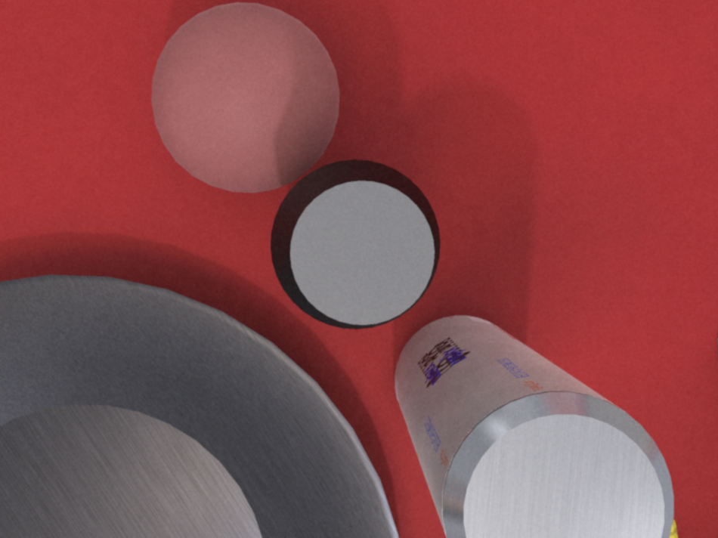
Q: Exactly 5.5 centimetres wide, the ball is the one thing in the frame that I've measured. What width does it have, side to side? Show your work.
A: True size = 5.5 cm (as stated)
So the width is 5.5 cm.
